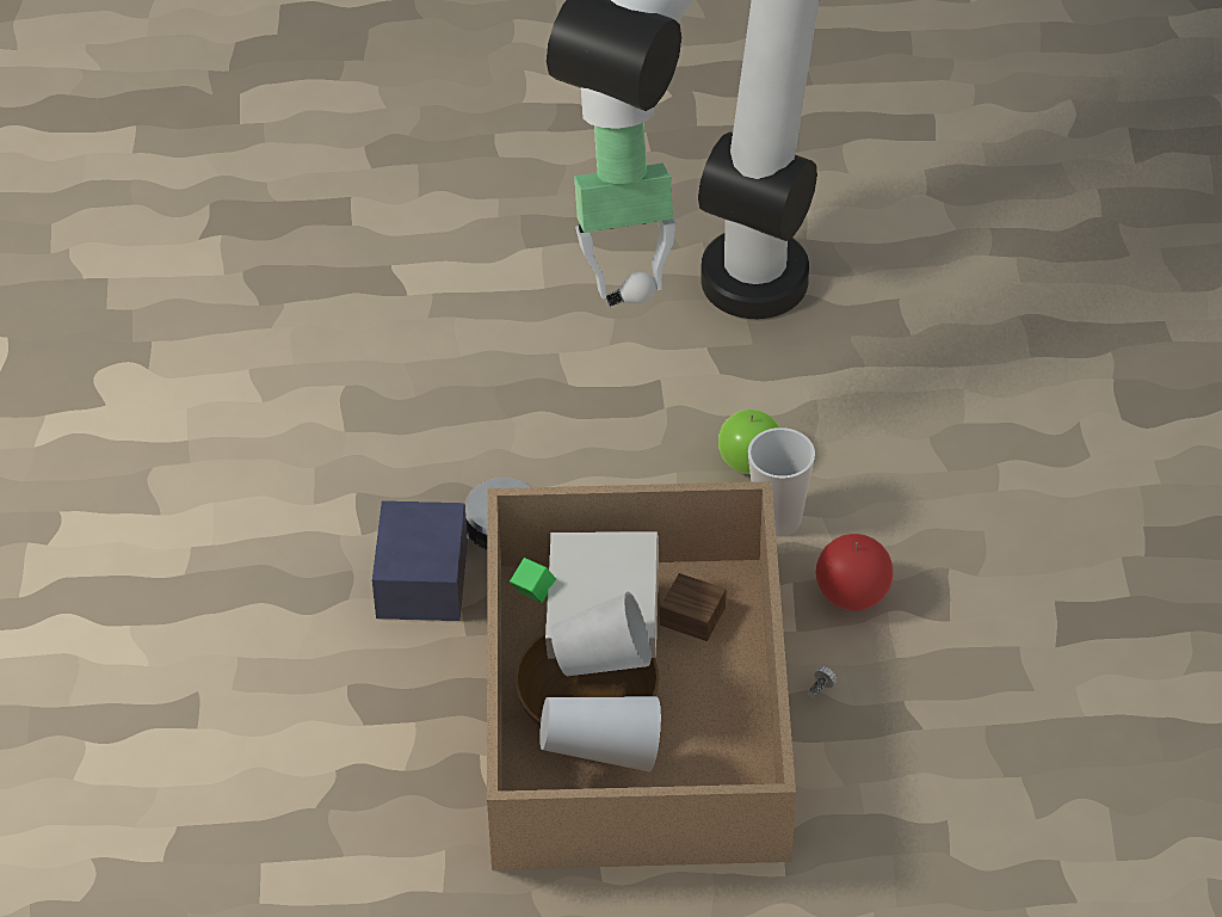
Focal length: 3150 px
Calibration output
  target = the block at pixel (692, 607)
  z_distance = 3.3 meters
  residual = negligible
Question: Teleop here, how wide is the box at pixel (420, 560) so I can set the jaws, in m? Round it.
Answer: Approx. 0.1 meters

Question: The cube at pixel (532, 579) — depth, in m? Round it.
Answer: Approx. 3.2 meters

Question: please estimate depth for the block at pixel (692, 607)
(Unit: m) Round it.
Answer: 3.3 meters

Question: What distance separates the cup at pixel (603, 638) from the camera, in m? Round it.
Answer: Approx. 3.1 meters

